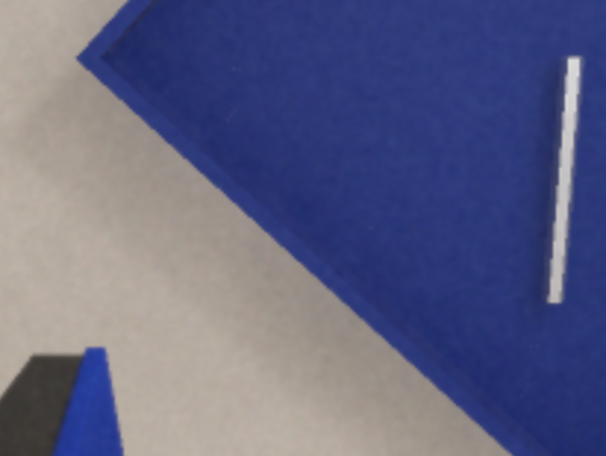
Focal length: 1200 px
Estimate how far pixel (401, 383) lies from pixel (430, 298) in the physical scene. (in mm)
Straight-line distance, pixel (430, 298) to pixel (401, 383): 28 millimetres.
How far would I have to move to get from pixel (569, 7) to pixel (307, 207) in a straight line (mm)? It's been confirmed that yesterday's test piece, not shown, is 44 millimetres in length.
Going straight from pixel (569, 7) to pixel (307, 207) covers 89 millimetres.
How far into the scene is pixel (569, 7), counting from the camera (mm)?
In camera coordinates, pixel (569, 7) has a depth of 316 millimetres.
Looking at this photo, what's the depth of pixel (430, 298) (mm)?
Pixel (430, 298) has a depth from the camera of 336 millimetres.
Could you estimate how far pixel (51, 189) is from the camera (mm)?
The range from the camera to pixel (51, 189) is 335 millimetres.
